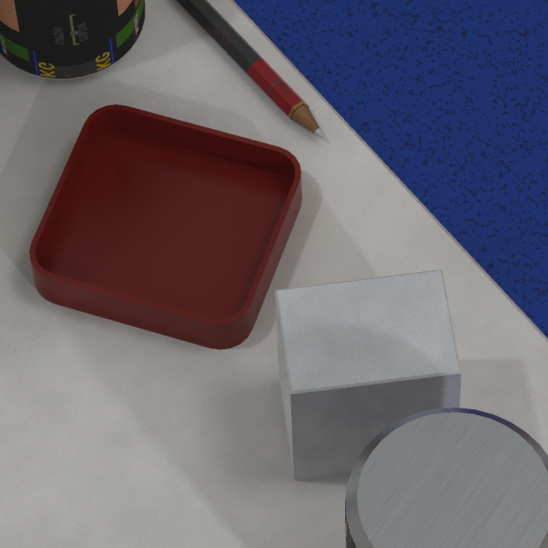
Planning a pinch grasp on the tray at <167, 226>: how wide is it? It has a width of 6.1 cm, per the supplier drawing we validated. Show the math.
Physical size ≈ 6.1 cm (from the question)
Answer: 6.1 cm
